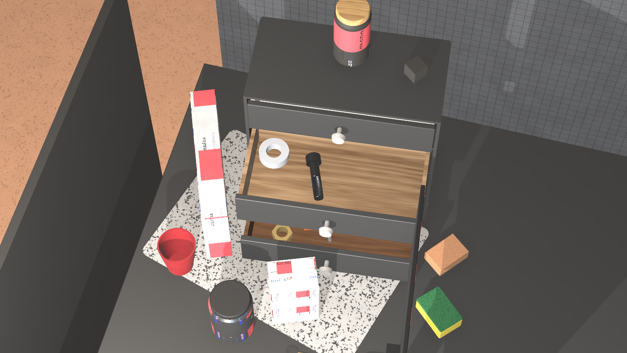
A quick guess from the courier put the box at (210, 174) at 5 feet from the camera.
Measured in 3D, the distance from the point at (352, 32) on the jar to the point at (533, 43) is 2 feet.
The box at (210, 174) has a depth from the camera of 8.8 feet.
